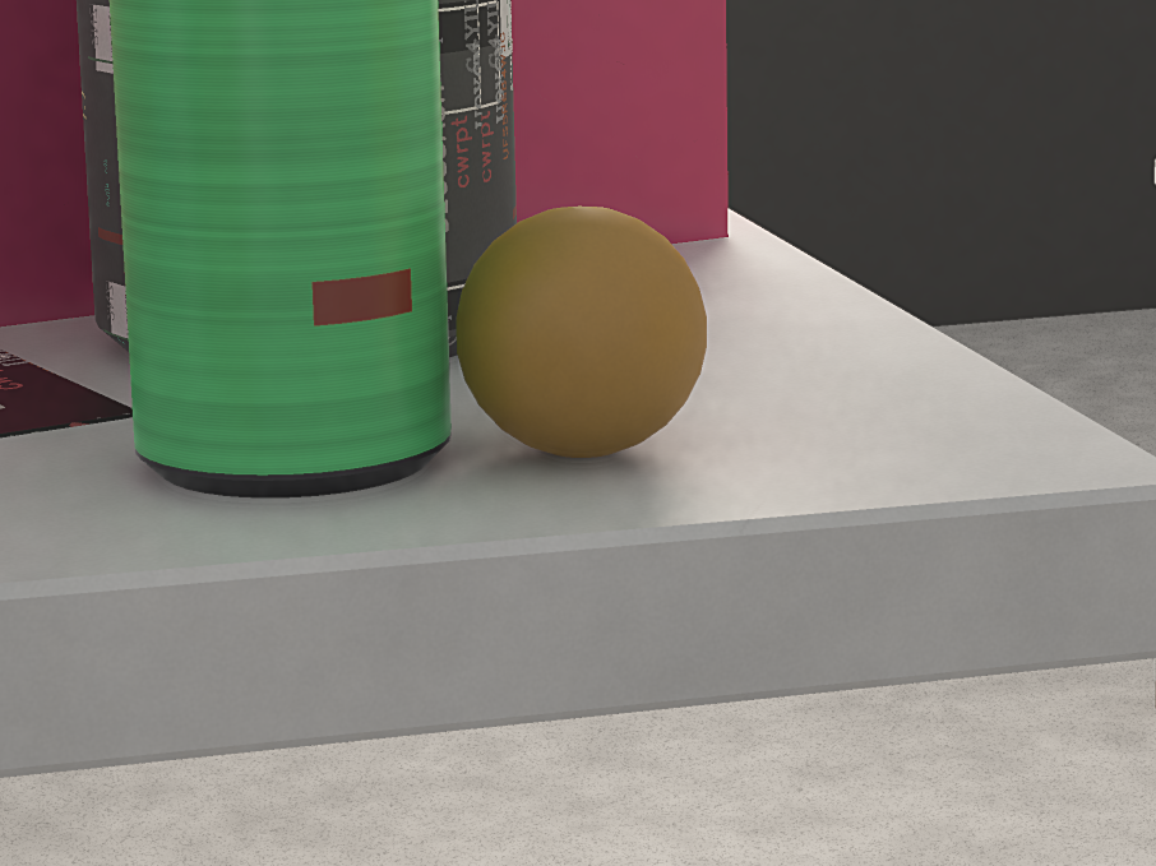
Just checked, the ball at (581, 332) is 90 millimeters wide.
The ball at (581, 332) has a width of 90 millimeters.
